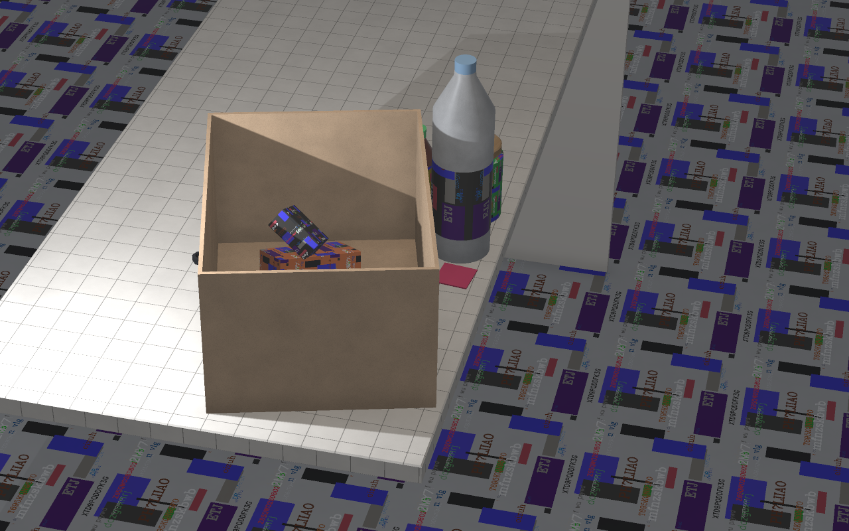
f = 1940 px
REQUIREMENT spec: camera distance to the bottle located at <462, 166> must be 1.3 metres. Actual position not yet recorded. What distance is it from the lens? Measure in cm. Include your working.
Physical size ≈ 8.6 cm
Edges: (432, 158), (493, 159)
Apparent size = √((493 − 432)² + (159 − 158)²) = 61 px
Distance = focal length × physical size ÷ apparent size = 1940 × 8.6 ÷ 61 = 273.5 cm
